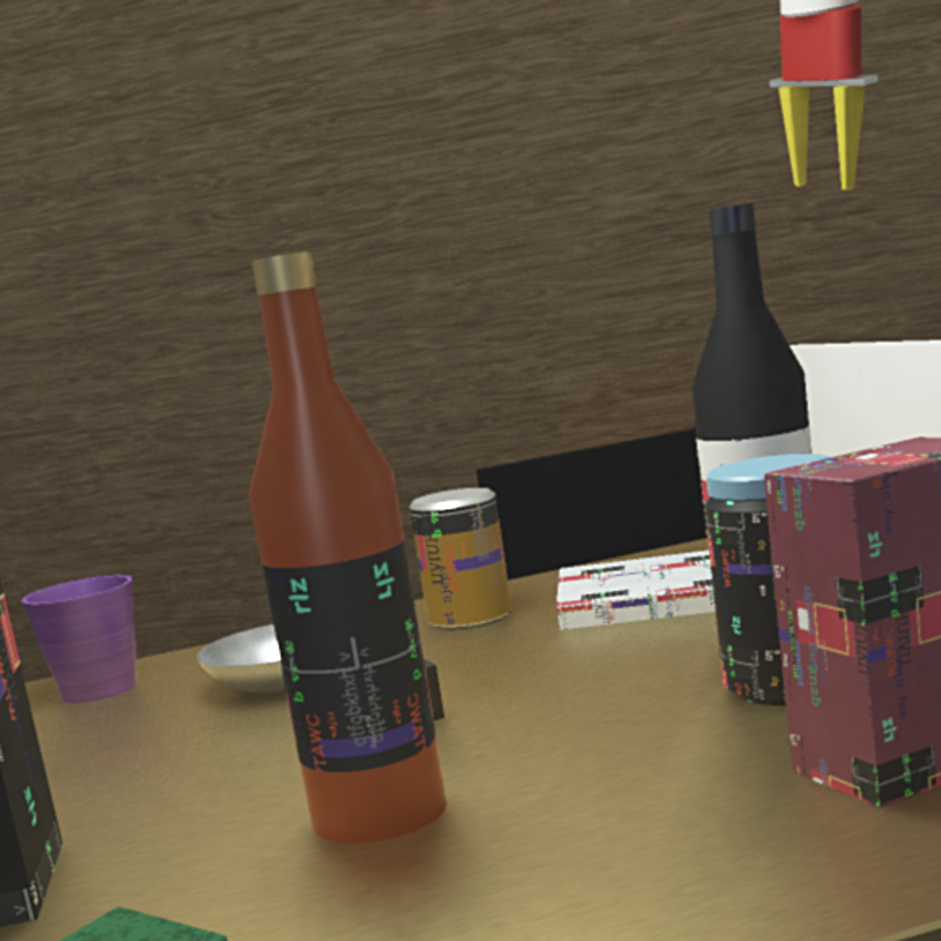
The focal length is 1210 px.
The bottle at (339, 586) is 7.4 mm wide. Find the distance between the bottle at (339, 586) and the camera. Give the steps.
7.4 mm can't be right, so I'll go by the picture.
Physical size ≈ 7.4 cm
Edge pixels: (261, 559), (403, 535)
Size in pixels = √((403 − 261)² + (559 − 535)²) = 144 px
Depth = focal length × physical size ÷ size in pixels = 1210 × 7.4 ÷ 144 = 62.2 cm
